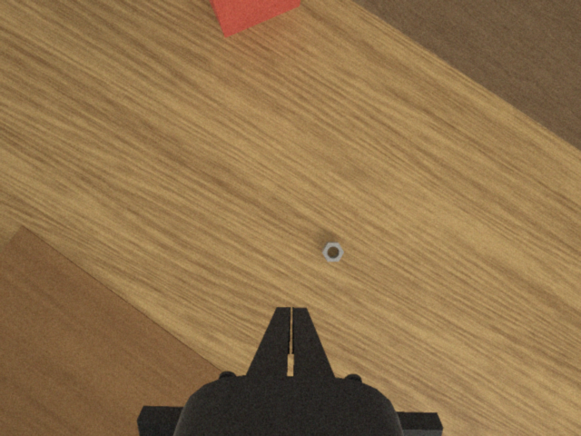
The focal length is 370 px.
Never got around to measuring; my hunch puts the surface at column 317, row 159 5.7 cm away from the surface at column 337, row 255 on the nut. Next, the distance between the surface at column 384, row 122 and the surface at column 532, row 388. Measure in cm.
22.6
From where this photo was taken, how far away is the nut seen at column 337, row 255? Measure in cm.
25.1
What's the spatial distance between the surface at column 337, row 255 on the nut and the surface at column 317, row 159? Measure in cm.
6.7
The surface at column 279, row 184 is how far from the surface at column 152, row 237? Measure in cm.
9.3
